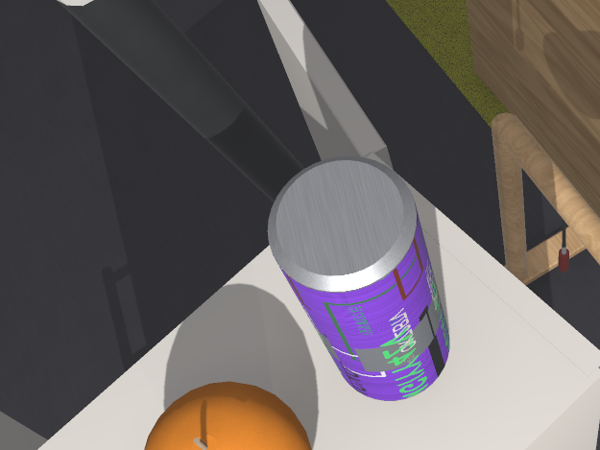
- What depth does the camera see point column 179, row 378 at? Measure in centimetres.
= 49.5
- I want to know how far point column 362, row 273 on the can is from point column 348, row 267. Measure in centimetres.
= 0.5
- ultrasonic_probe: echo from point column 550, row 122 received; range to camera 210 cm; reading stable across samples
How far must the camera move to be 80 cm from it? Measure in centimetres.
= 130
